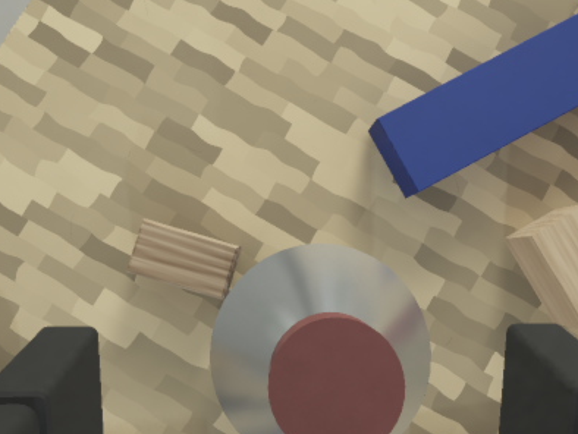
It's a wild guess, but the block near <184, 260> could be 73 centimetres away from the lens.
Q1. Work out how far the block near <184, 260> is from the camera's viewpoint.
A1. 24.6 centimetres

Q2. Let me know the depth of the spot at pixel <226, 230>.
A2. 26.8 centimetres

